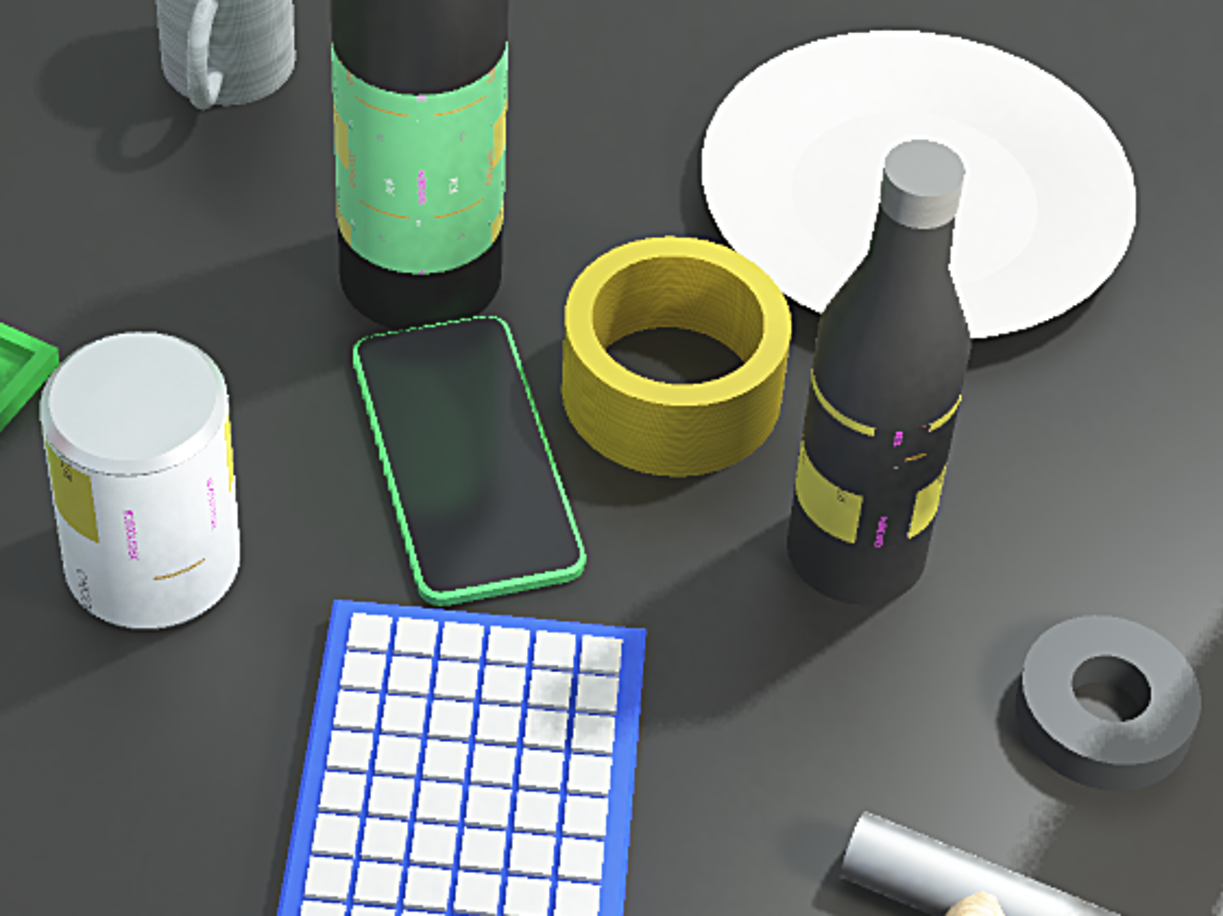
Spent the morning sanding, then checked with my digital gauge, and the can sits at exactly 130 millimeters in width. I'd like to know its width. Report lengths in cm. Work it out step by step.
Actual size = 13.0 cm (from the question)
No estimate is needed, so the answer is 13.0 cm.
